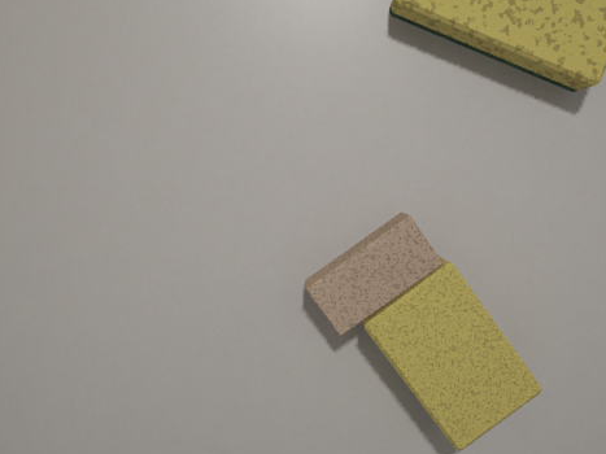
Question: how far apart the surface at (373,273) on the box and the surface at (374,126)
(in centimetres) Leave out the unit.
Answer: 8.2

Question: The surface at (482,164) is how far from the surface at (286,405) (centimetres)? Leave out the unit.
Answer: 17.5

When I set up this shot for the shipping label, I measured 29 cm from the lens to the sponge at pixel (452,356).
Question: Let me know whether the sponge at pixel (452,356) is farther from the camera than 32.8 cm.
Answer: no

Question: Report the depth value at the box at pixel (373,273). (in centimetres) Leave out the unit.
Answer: 29.1

